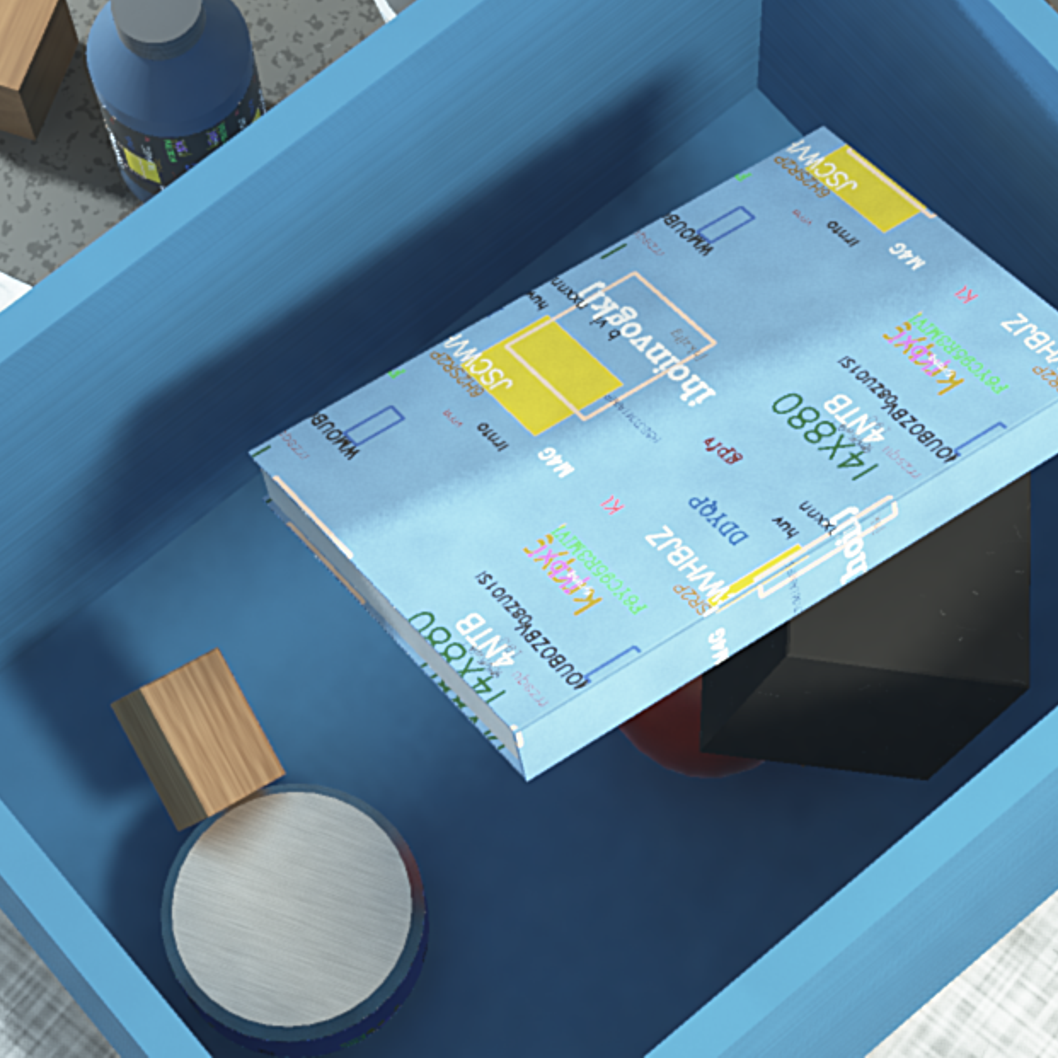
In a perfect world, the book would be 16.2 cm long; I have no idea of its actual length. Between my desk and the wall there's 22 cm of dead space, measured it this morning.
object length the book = 21.5 cm.
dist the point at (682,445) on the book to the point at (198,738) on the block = 21.1 cm.
